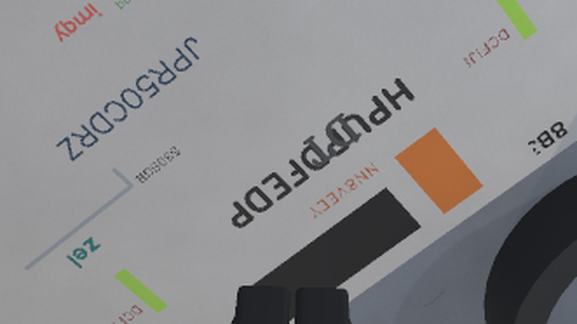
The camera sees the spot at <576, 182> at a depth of 286mm.
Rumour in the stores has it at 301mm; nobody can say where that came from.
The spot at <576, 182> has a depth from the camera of 286mm.
